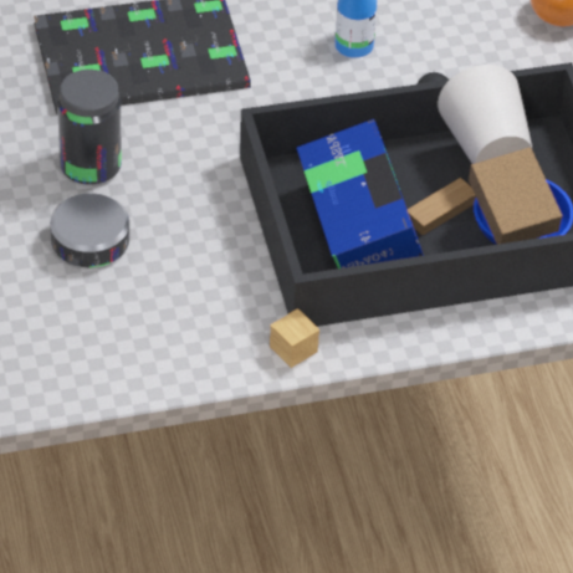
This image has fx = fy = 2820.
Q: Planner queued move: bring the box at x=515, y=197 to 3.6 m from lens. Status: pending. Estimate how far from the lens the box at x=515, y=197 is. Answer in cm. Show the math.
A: Physical size ≈ 7.5 cm
Endpoints: (484, 212), (546, 184)
Size in pixels = √((546 − 484)² + (212 − 184)²) = 68 px
Distance from the camera = focal length × physical size ÷ size in pixels = 2820 × 7.5 ÷ 68 = 311.0 cm
